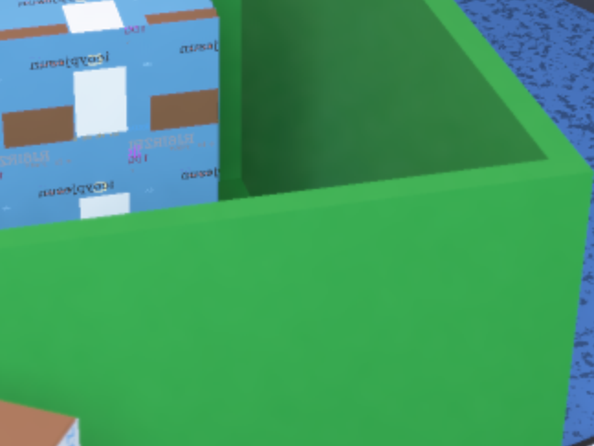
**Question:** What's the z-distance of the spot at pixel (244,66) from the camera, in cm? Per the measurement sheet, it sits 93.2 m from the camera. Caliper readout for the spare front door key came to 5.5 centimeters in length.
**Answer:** Roughly 93.2 centimeters. The 93.2 m figure must have the wrong number or unit.

